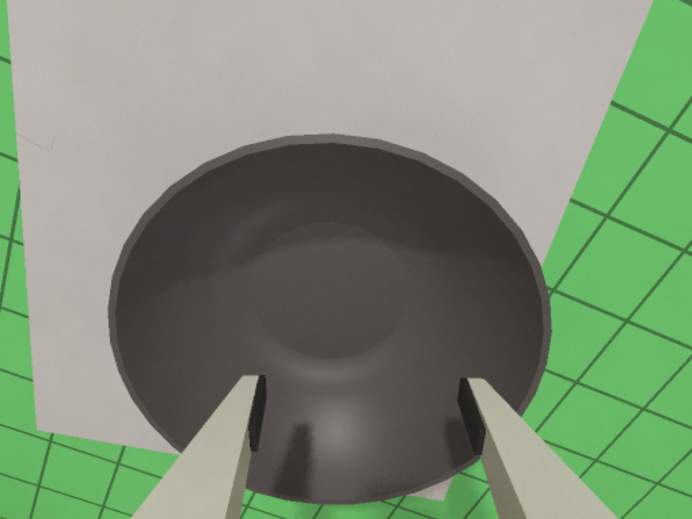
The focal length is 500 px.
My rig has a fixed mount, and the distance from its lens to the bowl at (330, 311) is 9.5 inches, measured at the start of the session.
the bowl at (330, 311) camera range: 9.5 inches
